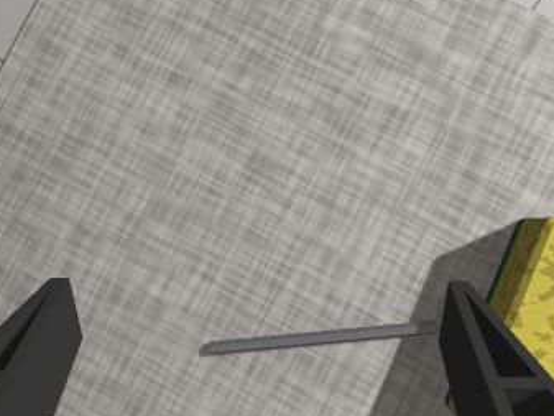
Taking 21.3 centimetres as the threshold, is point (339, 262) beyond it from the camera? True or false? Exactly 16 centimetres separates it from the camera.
false
